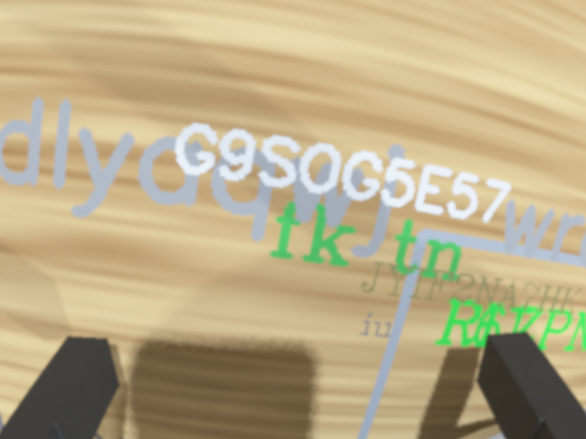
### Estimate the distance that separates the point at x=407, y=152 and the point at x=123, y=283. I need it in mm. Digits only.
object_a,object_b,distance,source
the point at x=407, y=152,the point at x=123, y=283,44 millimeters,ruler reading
44

